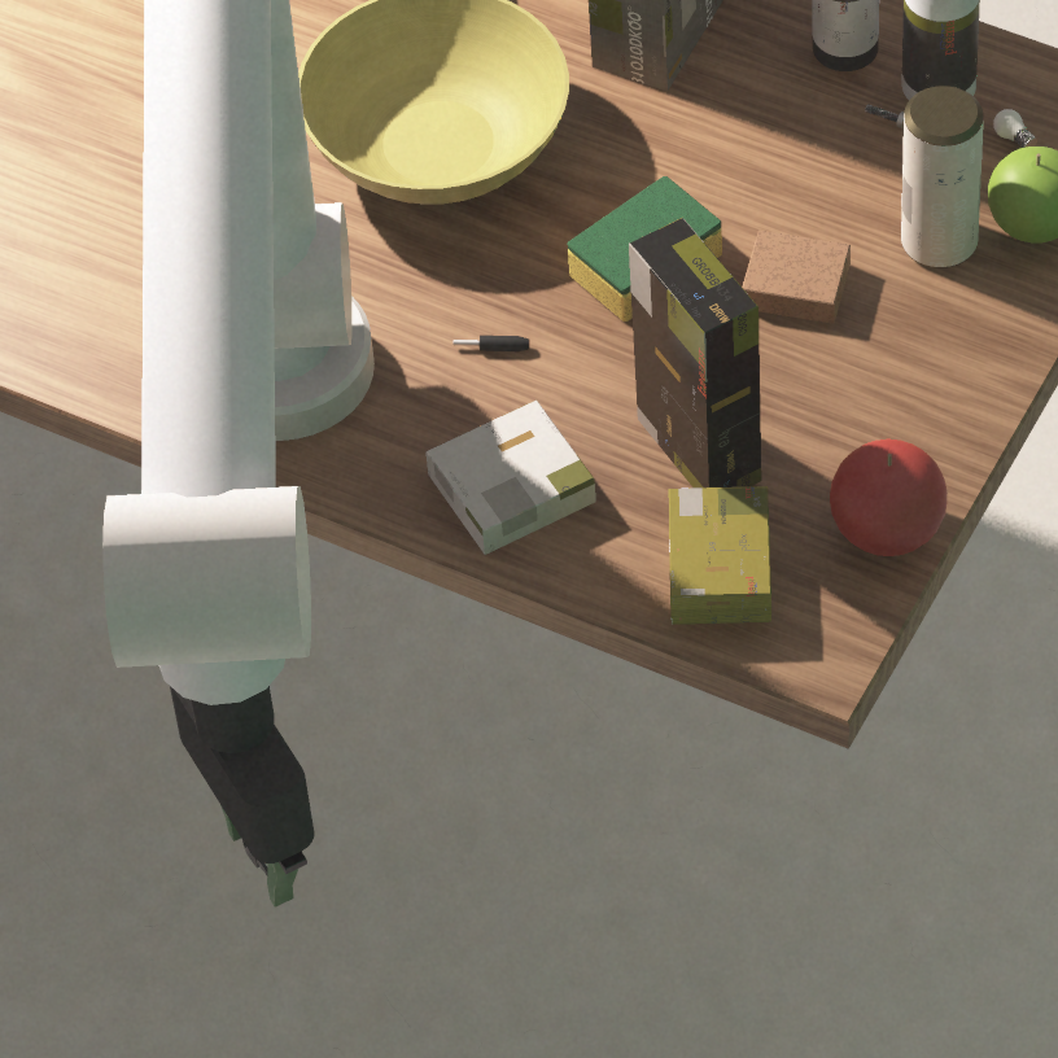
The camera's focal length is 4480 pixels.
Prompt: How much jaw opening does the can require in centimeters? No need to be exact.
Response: 5 centimeters

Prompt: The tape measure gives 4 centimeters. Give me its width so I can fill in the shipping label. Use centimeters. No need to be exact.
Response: 4 centimeters

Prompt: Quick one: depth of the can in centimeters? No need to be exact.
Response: 229 centimeters

